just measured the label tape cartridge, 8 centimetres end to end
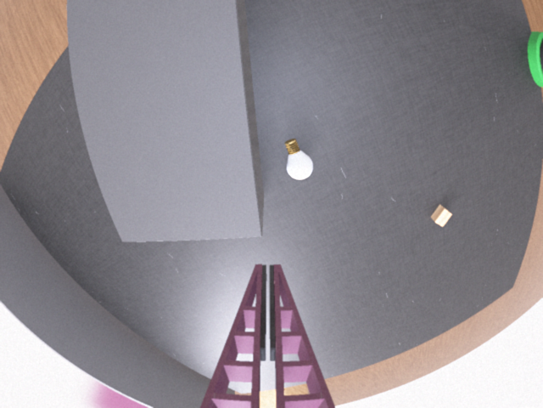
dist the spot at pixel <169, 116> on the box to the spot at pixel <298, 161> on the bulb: 12 centimetres.
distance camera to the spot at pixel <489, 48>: 16.1 centimetres.
